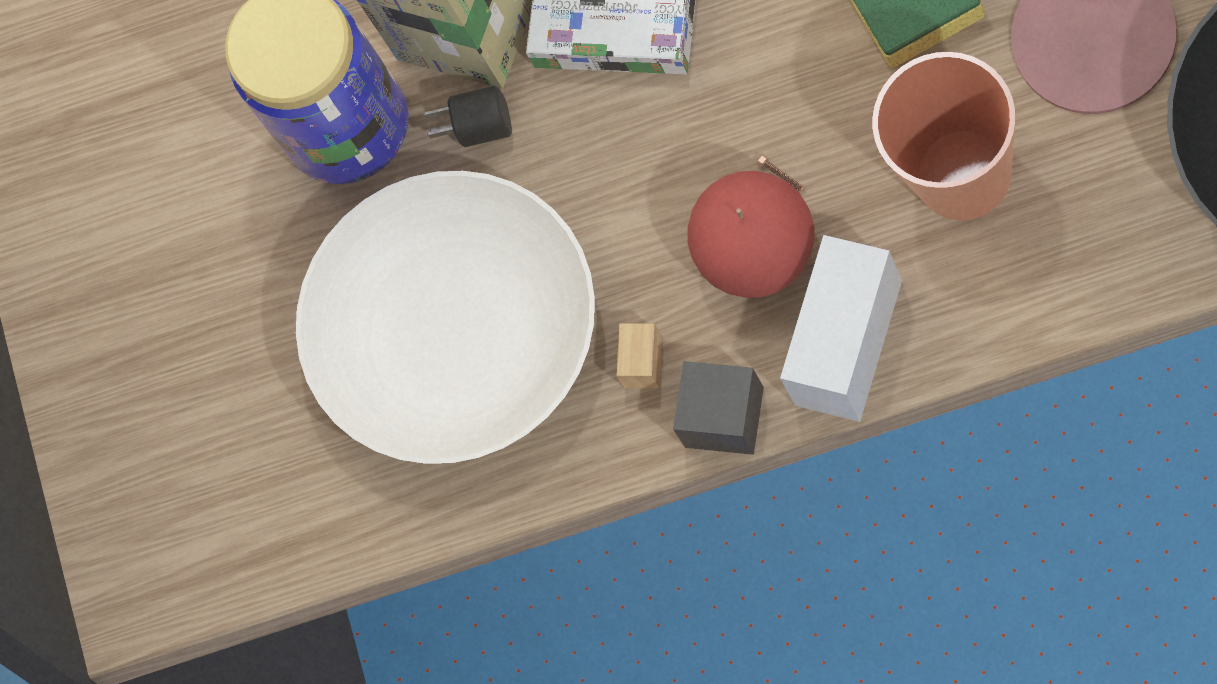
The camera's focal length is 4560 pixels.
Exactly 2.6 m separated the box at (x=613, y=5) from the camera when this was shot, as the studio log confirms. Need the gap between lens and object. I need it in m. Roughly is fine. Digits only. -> 2.6
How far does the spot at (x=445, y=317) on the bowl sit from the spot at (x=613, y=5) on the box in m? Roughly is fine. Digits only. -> 0.2
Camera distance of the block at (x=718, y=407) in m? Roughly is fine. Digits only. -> 2.5
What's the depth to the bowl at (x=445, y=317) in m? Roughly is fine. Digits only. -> 2.6
